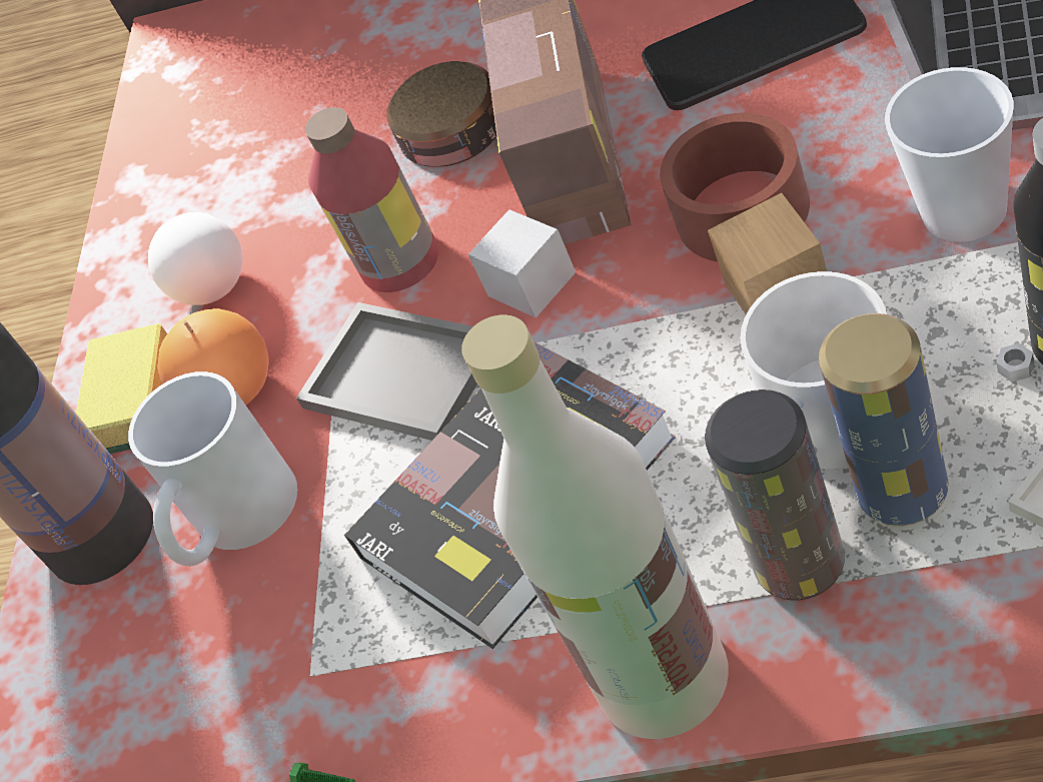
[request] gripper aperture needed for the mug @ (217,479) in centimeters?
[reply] 7.4 cm
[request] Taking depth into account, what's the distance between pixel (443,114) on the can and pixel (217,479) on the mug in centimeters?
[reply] 35.1 cm
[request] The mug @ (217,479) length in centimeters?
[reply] 11.5 cm
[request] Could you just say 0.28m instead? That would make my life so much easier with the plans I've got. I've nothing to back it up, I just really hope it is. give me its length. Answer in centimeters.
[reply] 11.5 cm
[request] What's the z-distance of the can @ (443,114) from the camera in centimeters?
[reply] 126.1 cm
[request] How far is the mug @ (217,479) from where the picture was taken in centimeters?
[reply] 104.5 cm
